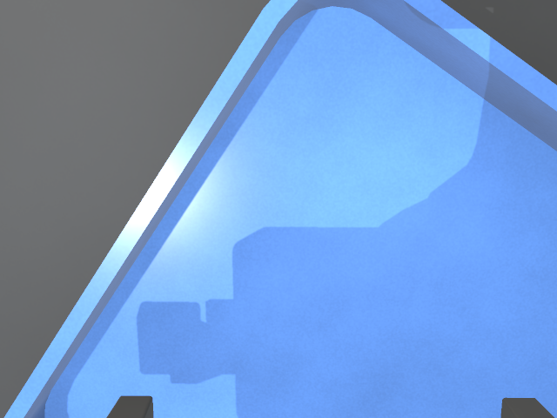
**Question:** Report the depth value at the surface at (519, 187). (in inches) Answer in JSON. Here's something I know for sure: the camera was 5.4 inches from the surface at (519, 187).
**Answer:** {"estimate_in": 5.4}

